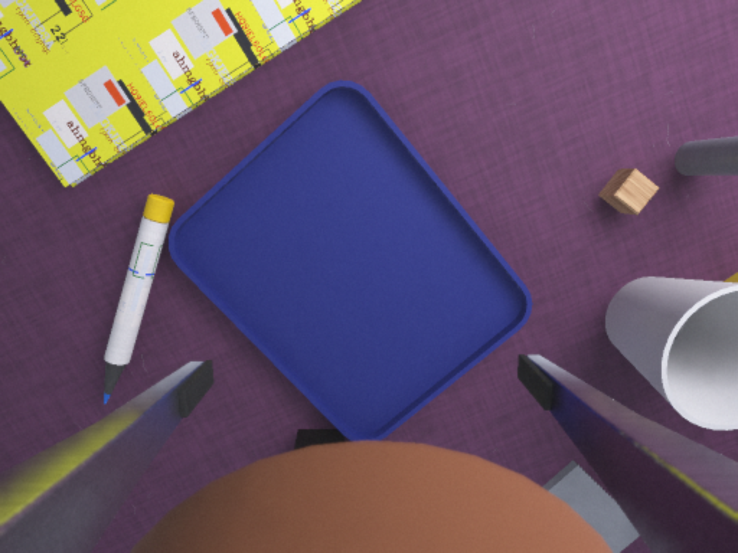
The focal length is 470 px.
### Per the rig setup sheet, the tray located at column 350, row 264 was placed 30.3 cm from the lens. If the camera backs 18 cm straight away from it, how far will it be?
That comes to 48.3 cm.

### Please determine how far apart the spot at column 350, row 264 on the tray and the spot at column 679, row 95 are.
23 cm

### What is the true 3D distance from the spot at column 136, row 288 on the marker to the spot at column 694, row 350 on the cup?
I get 35.7 cm.

